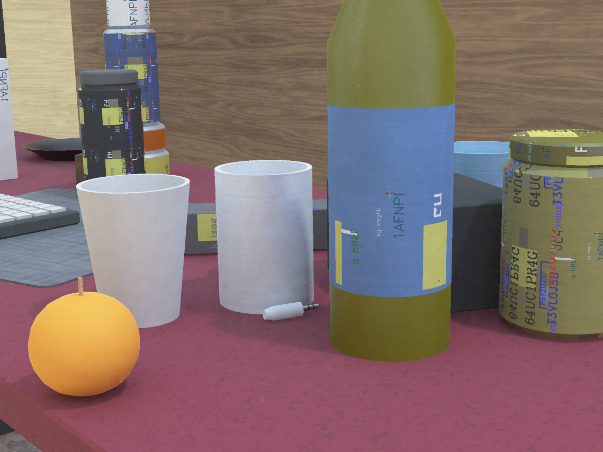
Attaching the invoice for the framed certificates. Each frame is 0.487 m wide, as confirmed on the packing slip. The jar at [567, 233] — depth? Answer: 0.549 m
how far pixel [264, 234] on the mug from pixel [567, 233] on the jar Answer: 0.199 m
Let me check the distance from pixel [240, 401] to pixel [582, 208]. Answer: 0.235 m
